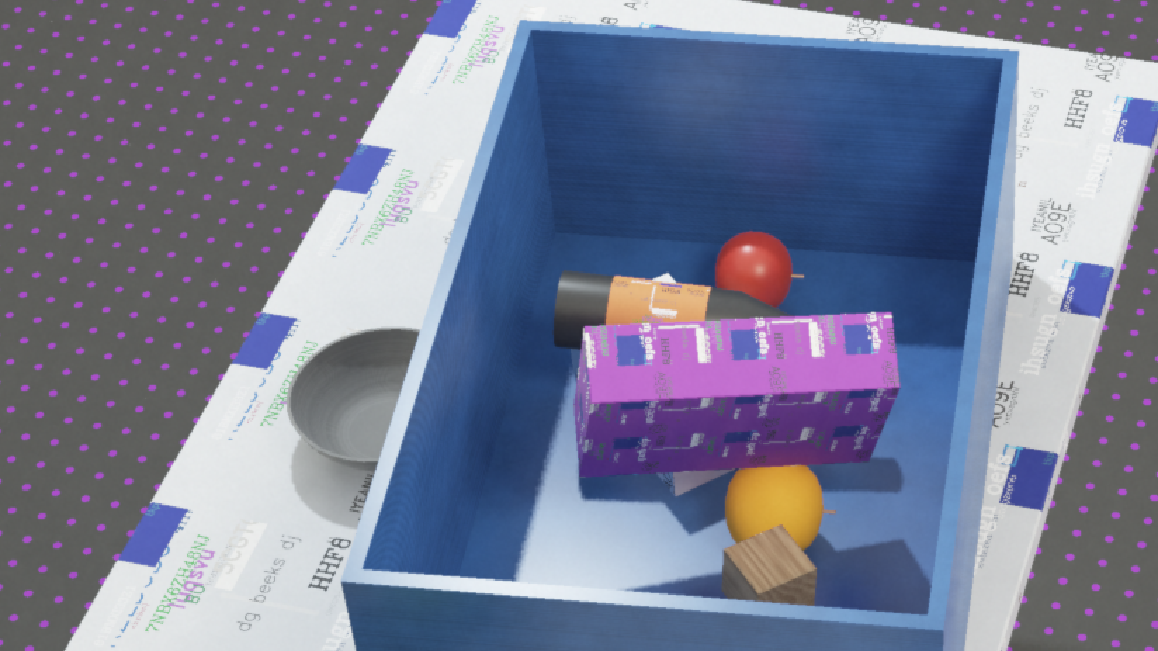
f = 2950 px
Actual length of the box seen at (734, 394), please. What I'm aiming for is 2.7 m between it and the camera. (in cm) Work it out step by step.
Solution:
Depth ≈ 207.5 cm
Endpoints: (573, 402), (899, 384)
Span in the image = √((899 − 573)² + (402 − 384)²) = 326 px
Real span = depth × span in the image ÷ focal length = 207.5 × 326 ÷ 2950 = 22.9 cm
